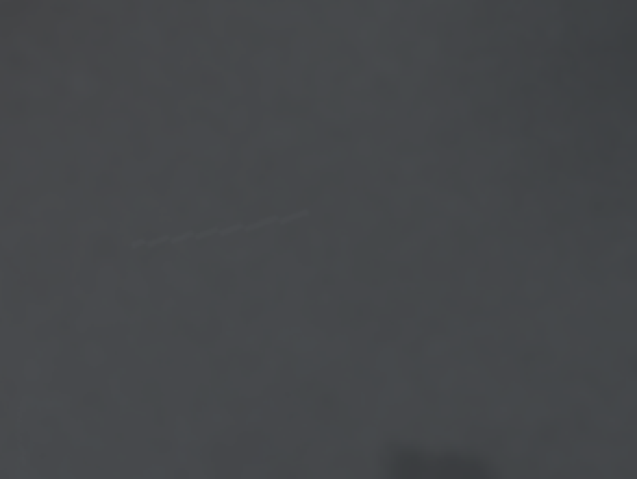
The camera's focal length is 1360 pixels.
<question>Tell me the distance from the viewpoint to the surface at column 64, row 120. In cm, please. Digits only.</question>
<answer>15.9</answer>
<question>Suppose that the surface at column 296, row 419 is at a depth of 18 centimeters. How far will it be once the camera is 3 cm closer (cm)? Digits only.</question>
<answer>15</answer>
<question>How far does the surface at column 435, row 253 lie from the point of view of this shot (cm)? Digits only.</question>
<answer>16.5</answer>
